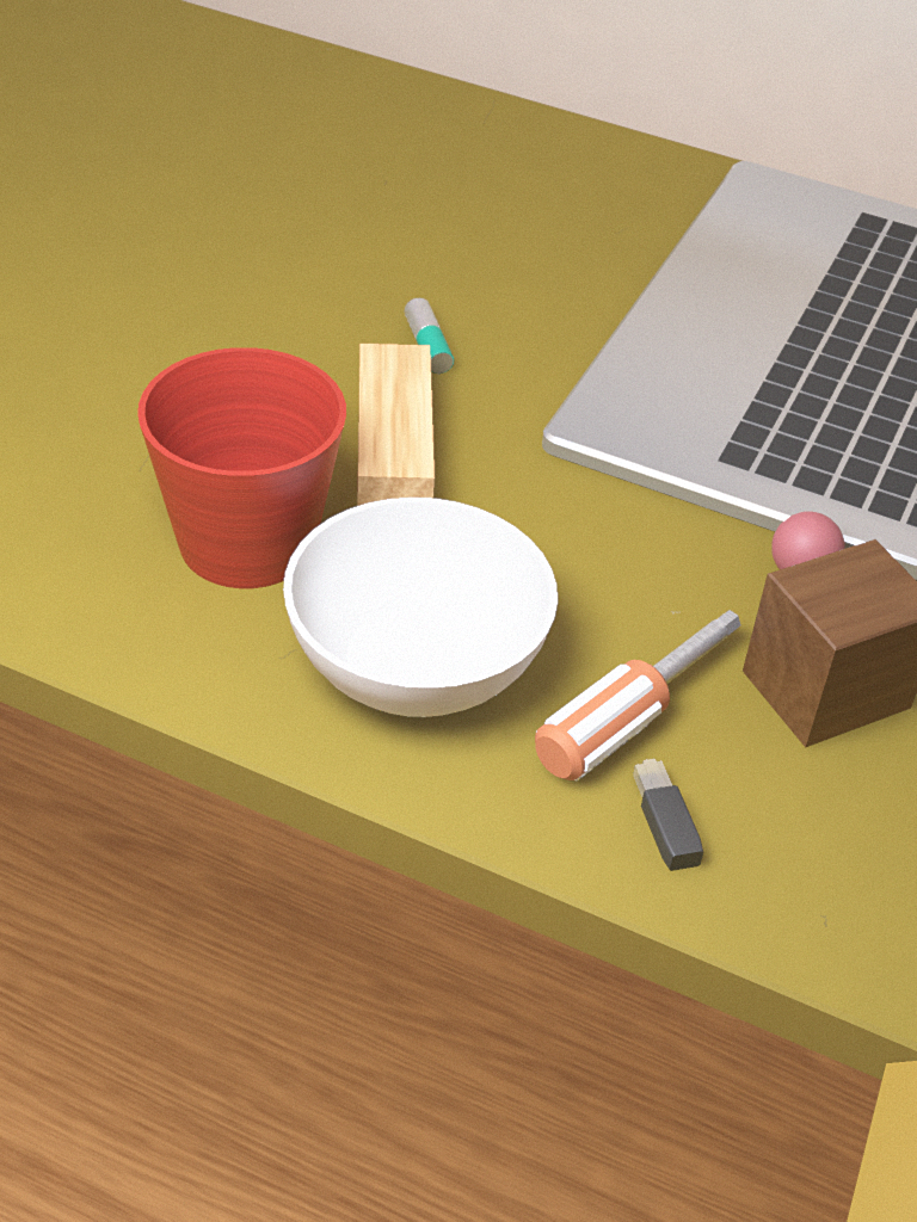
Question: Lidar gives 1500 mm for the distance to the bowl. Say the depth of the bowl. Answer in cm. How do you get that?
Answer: Distance ≈ 150.0 cm (given)
So the depth is 150.0 cm.
